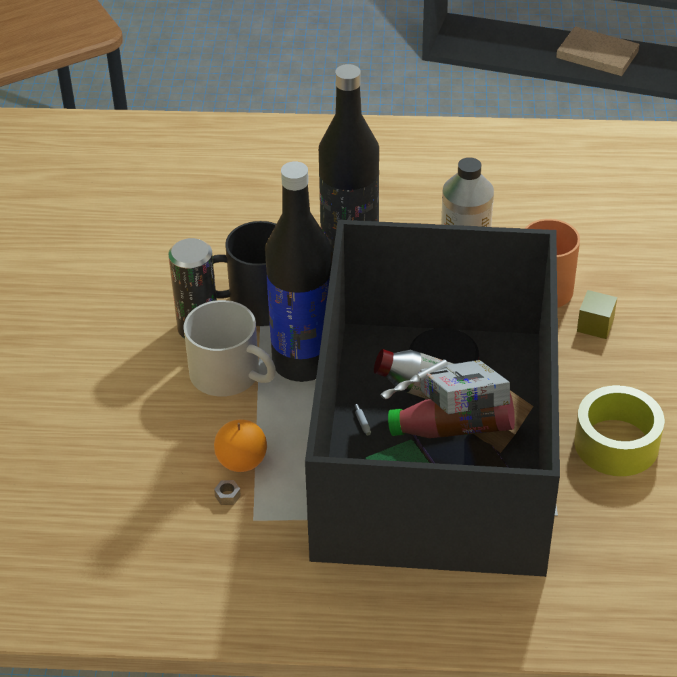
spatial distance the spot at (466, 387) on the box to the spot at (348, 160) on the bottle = 0.37m
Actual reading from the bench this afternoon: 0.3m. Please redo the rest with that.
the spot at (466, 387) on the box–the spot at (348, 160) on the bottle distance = 0.3m
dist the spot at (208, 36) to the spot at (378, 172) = 1.77m
